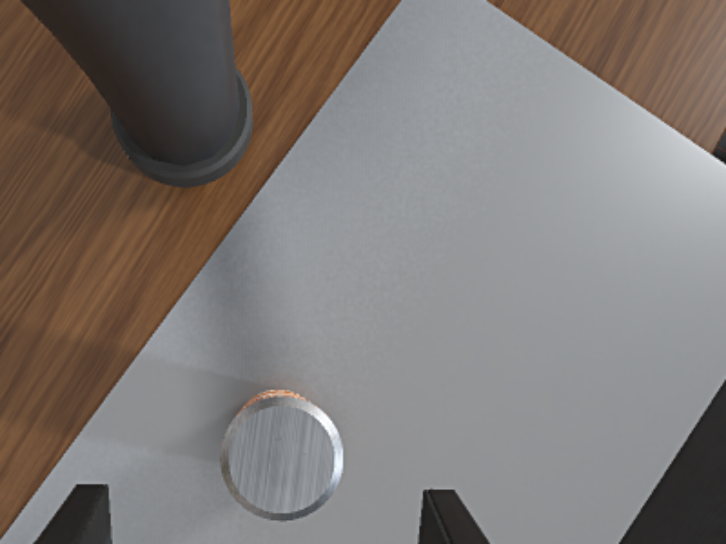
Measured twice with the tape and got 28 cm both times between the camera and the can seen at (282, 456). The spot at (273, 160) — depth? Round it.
46 cm

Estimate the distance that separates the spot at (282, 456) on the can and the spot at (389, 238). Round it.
22 cm

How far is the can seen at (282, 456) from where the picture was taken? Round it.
28 cm

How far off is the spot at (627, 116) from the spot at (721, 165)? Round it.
8 cm

